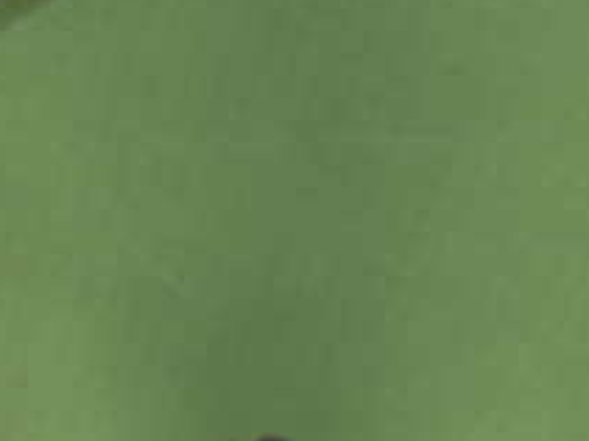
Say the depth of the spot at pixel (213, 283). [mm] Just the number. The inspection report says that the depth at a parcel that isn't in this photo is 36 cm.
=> 296
